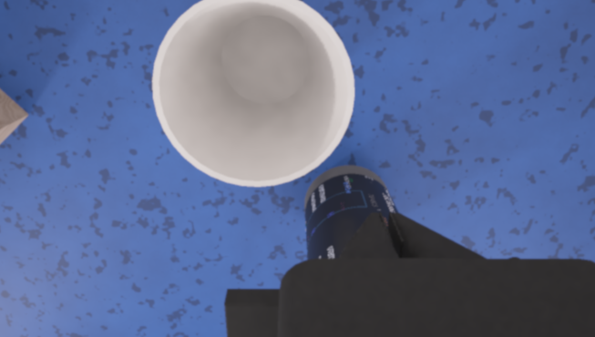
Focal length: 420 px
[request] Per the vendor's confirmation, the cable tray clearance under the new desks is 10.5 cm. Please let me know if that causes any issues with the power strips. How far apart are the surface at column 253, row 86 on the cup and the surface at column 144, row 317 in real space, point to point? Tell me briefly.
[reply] Just about 22.9 cm.
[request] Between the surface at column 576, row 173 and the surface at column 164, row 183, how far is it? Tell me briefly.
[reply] roughly 30.7 cm
